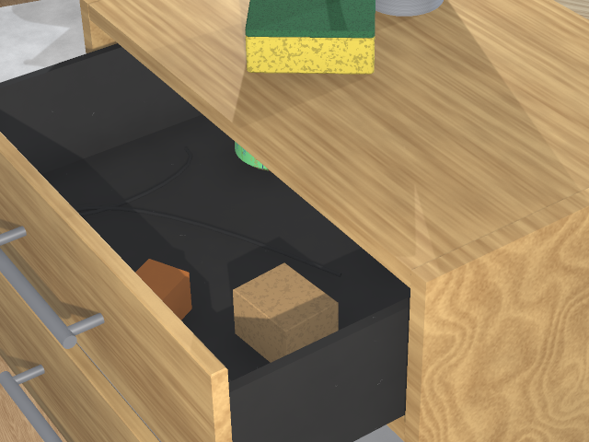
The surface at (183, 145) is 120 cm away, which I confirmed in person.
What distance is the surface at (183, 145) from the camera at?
120 cm.

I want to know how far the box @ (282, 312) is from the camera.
95.9 cm.

